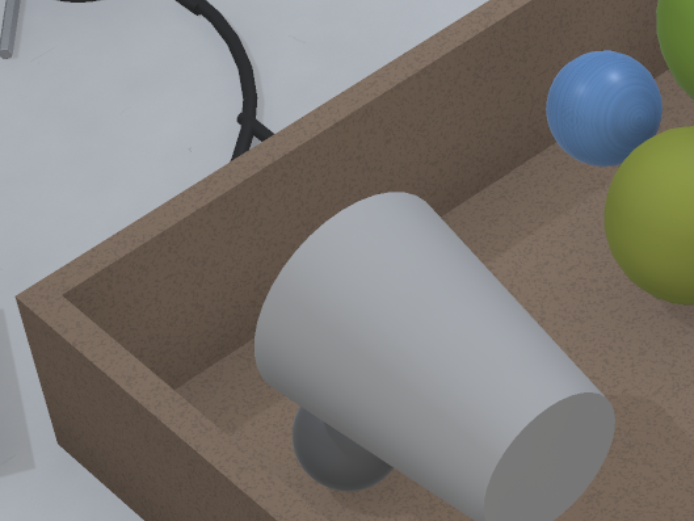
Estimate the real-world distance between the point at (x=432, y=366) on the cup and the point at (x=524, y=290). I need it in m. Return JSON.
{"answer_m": 0.17}

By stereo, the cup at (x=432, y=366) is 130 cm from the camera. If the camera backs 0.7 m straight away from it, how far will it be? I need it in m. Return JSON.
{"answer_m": 2}

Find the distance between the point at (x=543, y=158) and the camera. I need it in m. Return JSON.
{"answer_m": 1.52}

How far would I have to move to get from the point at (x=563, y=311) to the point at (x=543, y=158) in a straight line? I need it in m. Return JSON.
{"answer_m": 0.08}

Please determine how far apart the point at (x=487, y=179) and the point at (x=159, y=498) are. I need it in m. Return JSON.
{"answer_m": 0.2}

